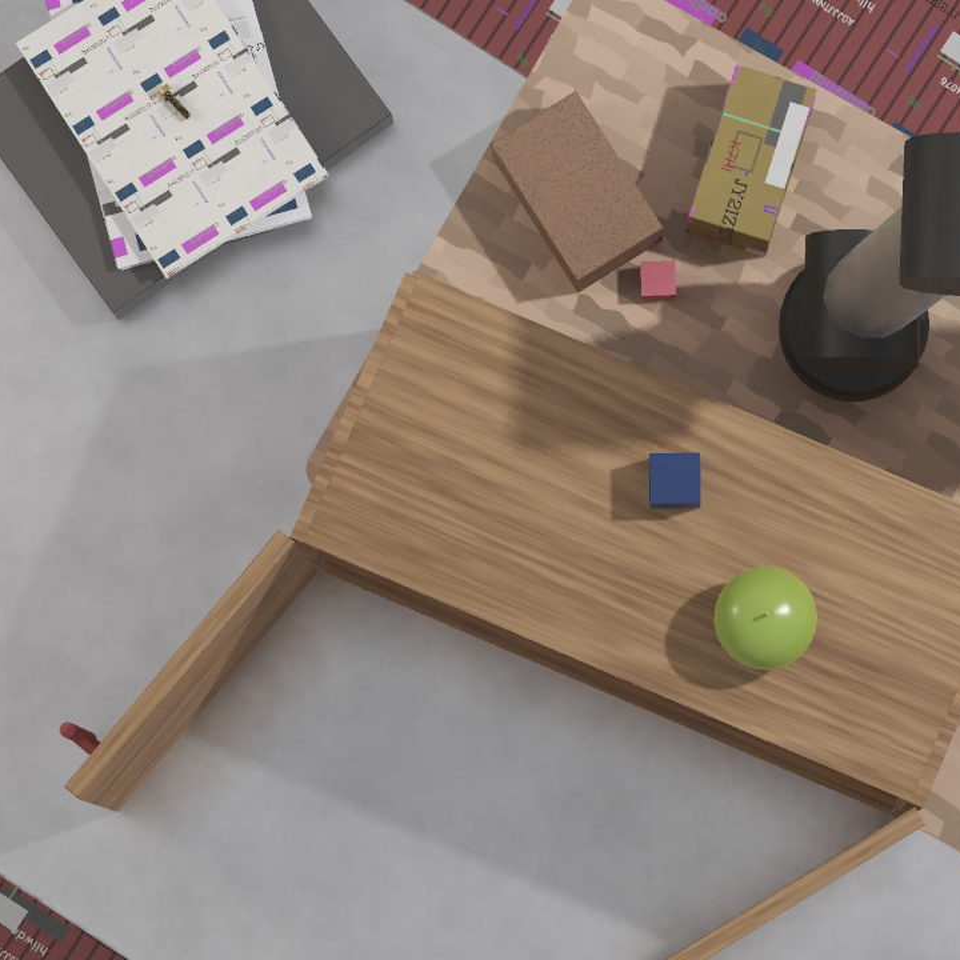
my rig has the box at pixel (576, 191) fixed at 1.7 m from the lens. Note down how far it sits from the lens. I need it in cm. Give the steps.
Depth = 170.0 cm (as stated)
Answer: 170.0 cm
